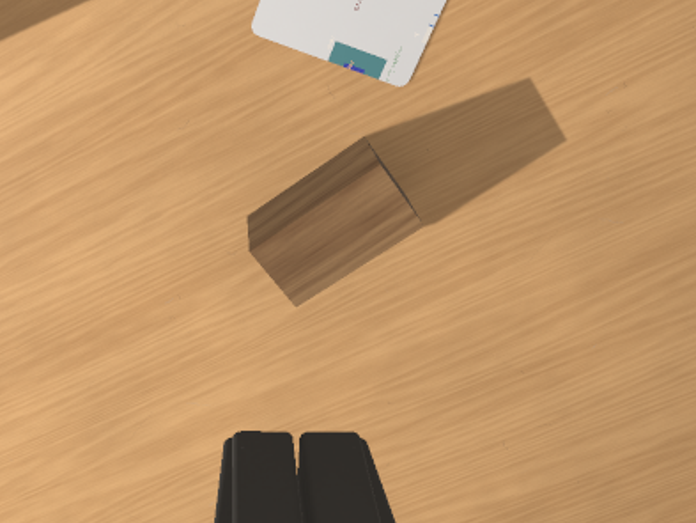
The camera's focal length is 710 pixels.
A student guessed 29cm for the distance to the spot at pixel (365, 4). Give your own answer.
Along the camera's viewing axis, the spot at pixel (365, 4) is 21.6cm out.
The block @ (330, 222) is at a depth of 22cm.
